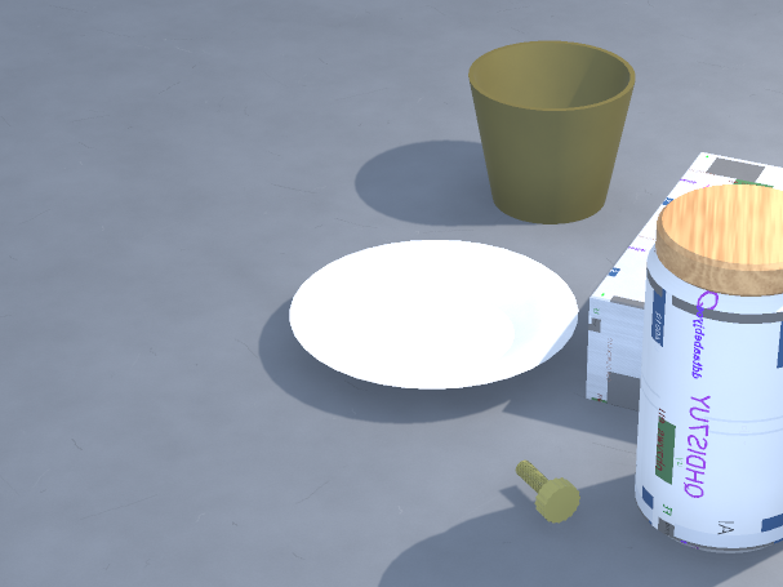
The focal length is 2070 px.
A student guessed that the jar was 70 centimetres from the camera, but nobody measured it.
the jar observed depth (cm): 84
